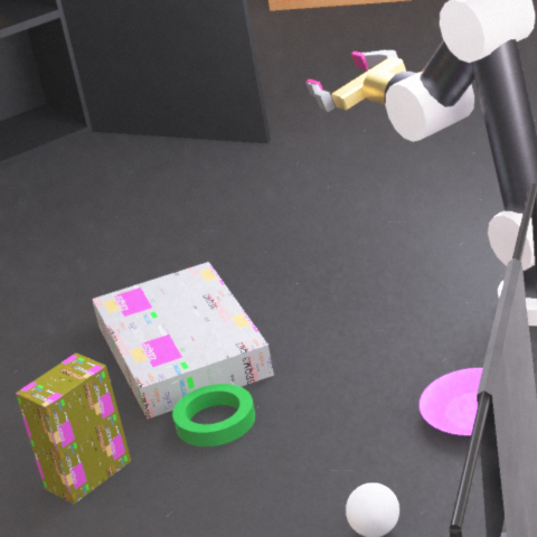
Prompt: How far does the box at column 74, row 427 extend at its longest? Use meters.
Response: 0.17

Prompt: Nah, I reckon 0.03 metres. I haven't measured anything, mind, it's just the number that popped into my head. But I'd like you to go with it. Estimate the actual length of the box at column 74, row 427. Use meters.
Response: 0.17

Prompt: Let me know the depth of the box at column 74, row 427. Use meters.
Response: 1.8

